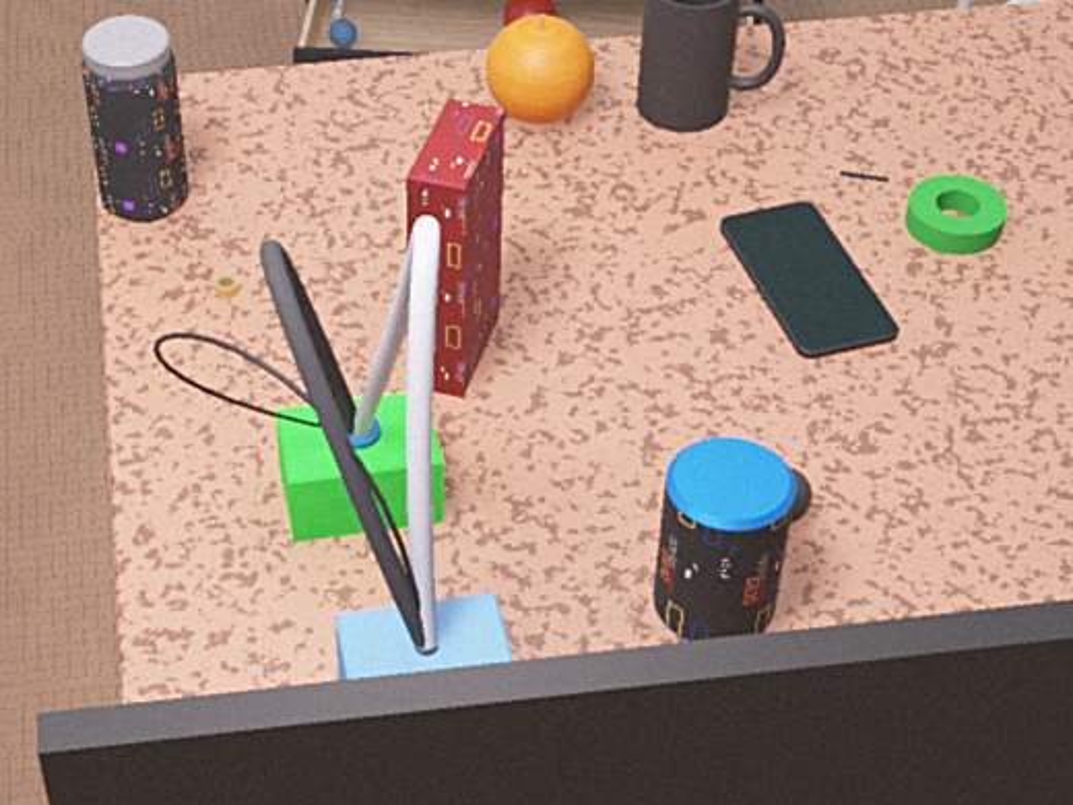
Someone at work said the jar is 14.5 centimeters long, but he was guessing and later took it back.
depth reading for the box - 132 centimeters
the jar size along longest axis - 14.7 centimeters
